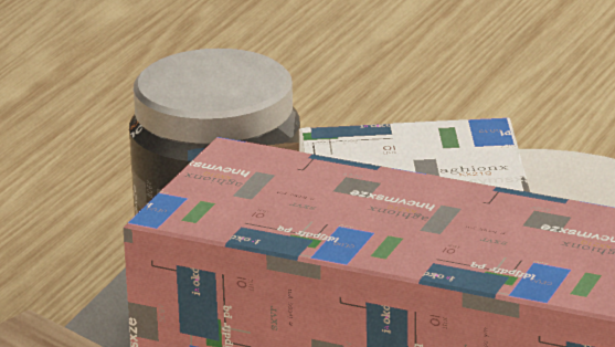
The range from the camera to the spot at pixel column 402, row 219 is 68.5 cm.
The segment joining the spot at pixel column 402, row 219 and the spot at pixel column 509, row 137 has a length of 19.6 cm.
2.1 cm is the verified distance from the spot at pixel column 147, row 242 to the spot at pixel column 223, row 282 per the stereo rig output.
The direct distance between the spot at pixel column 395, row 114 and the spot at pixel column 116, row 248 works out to 17.9 cm.
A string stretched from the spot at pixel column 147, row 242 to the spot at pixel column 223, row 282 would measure 2.1 cm.
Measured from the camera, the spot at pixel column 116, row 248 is 121.9 cm away.
